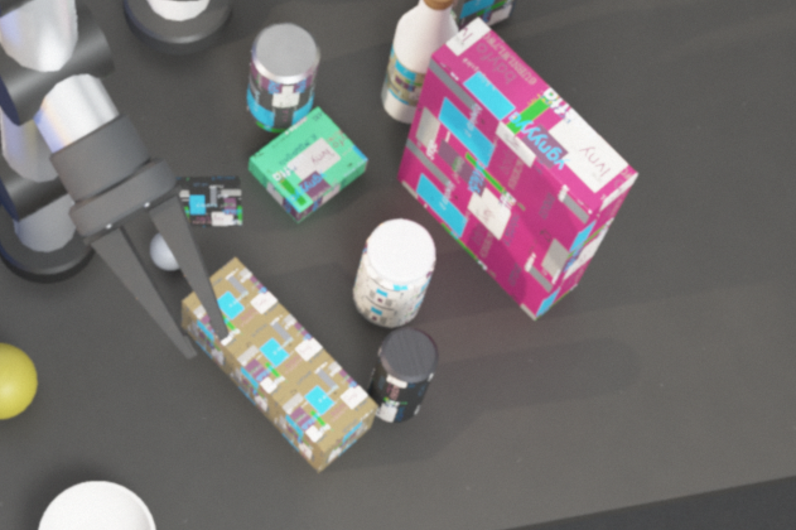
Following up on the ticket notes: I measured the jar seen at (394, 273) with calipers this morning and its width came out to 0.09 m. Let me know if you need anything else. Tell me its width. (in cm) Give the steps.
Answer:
Physical size ≈ 9.0 cm, as given
There's nothing to calculate: the width is 9.0 cm.
